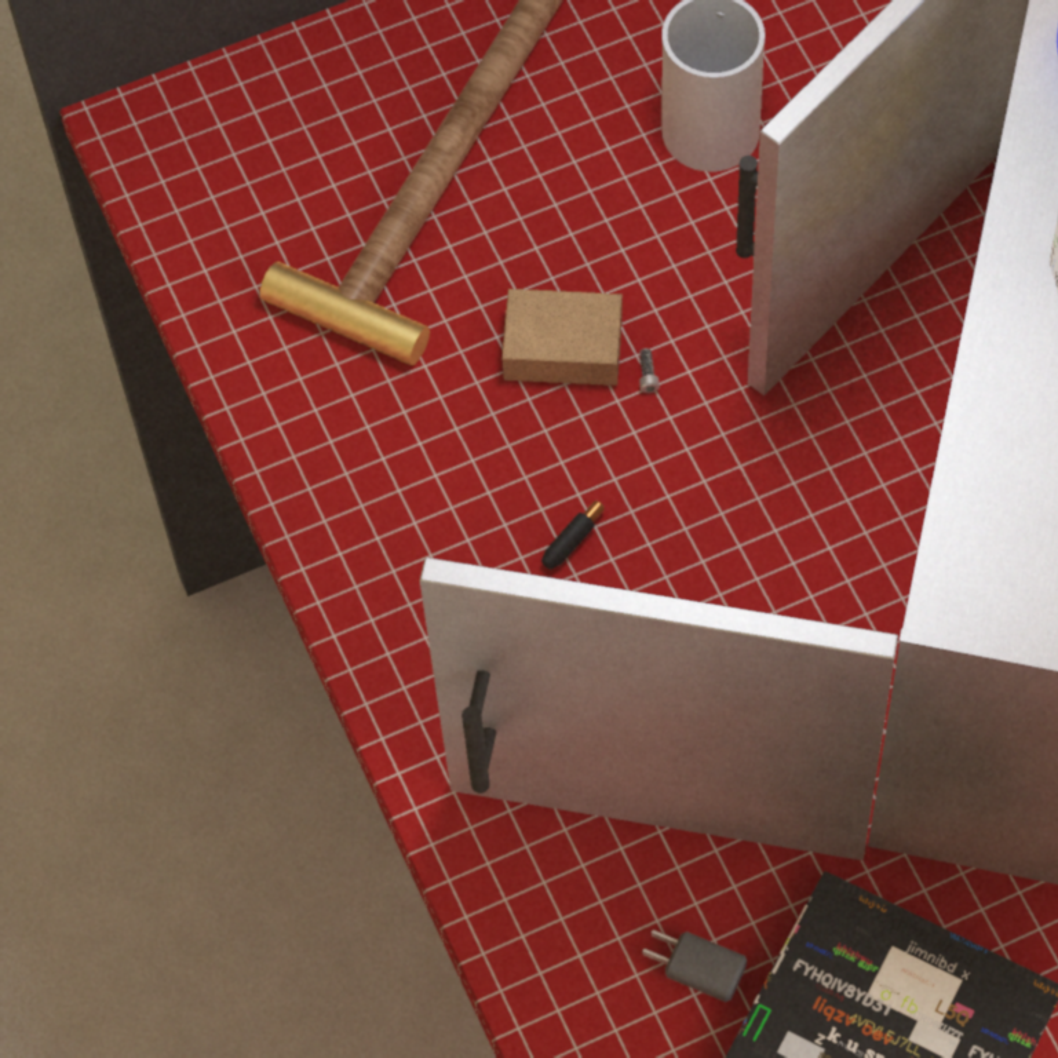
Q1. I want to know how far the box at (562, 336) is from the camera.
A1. Roughly 2.09 m from the viewpoint.

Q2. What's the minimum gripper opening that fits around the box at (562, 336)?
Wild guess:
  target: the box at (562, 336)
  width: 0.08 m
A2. I'd put it at 0.07 m.

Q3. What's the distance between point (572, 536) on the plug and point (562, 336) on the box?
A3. Looks like 0.14 m.

